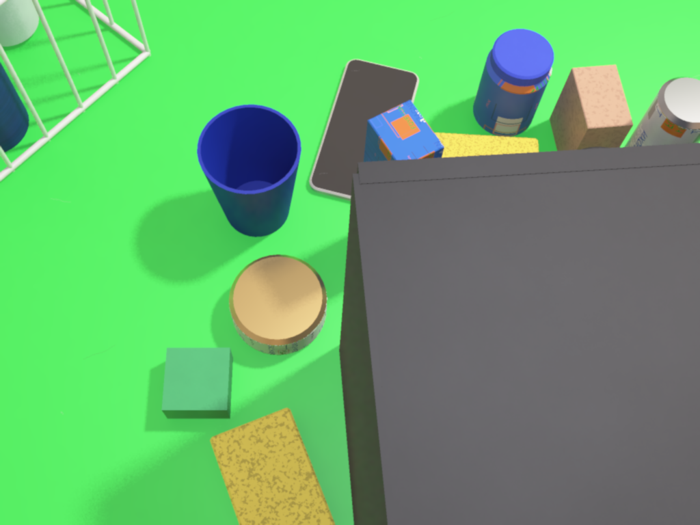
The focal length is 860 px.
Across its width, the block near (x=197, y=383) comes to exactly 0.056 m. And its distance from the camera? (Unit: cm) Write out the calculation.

Actual size ~ 5.6 cm (as stated)
Edges: (164, 382), (231, 383)
Apparent size = sqrt((231 - 164)**2 + (383 - 382)**2) = 67 px
Distance = focal length * actual size / apparent size = 860 * 5.6 / 67 = 71.9 cm
